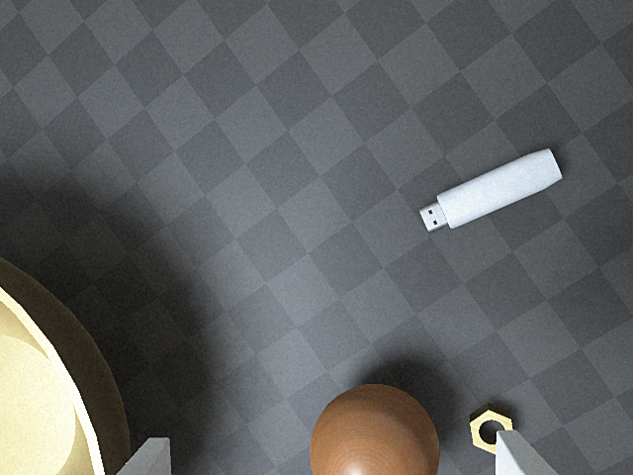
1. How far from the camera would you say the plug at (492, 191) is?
Approximately 174 mm.
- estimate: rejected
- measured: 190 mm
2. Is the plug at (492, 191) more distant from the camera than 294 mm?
No.
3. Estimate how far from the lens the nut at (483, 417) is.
Approximately 200 mm.
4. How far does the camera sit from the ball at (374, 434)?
Approximately 178 mm.
